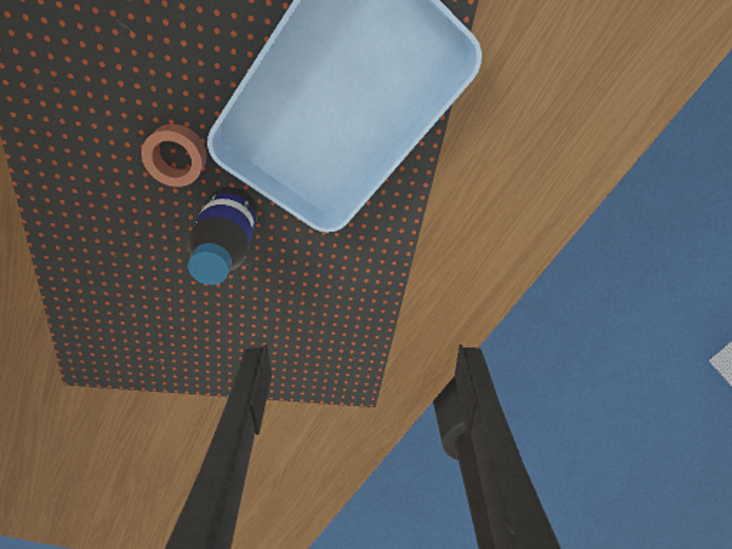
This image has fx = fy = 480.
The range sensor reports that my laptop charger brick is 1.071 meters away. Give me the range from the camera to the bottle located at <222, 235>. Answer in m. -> 0.375
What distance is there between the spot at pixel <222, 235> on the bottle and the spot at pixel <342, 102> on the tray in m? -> 0.147
